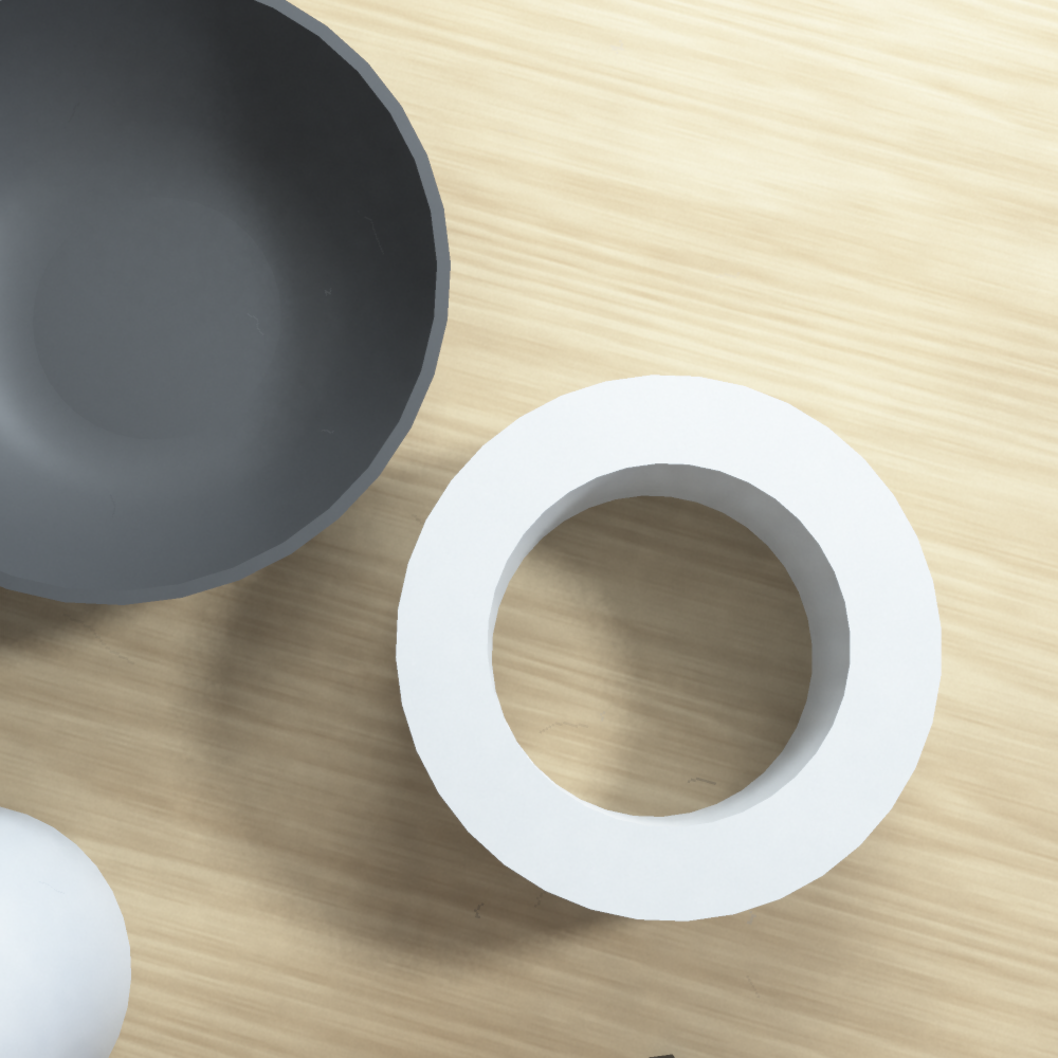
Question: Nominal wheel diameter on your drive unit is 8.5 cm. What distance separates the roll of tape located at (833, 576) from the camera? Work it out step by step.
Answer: True span ~ 11.3 cm
Endpoints: (397, 638), (940, 657)
Apparent span = sqrt((940 - 397)**2 + (657 - 638)**2) = 543 px
Focal length ~ 1710 px
Distance = focal length * true span / apparent span = 1710 * 11.3 / 543 = 35.6 cm
